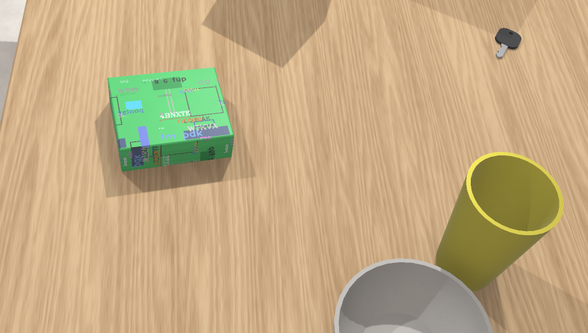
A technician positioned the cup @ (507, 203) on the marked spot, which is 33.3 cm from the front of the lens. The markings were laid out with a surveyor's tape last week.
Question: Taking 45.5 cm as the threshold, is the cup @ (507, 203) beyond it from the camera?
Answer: Nope

